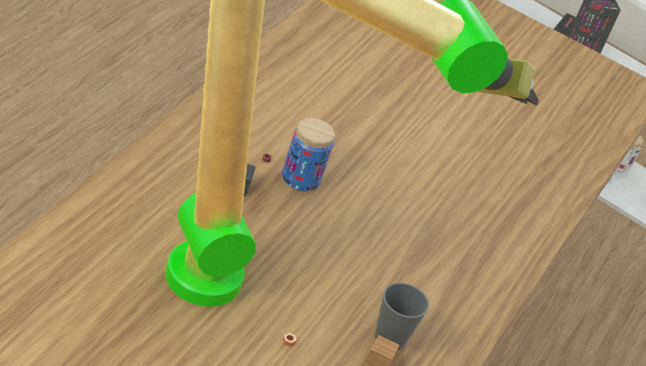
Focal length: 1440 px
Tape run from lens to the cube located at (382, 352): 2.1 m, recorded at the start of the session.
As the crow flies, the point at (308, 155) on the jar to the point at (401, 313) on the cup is 0.31 m.
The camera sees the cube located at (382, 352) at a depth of 2.1 m.
